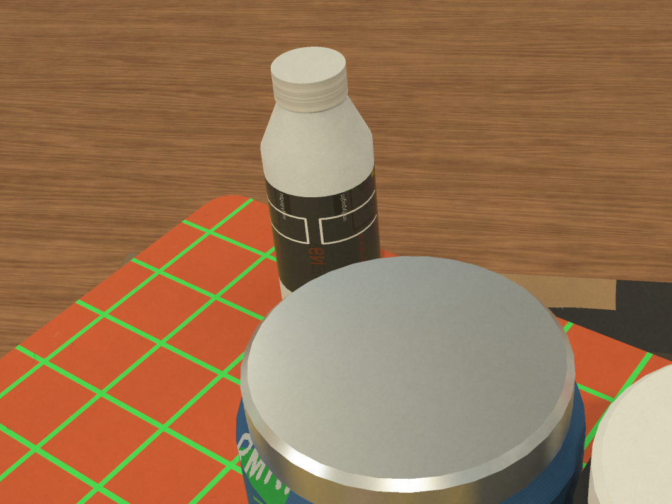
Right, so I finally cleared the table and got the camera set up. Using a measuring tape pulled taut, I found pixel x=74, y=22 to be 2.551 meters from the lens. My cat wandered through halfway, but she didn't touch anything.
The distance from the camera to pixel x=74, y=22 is 2.551 meters.
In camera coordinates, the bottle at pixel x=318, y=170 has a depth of 0.439 meters.
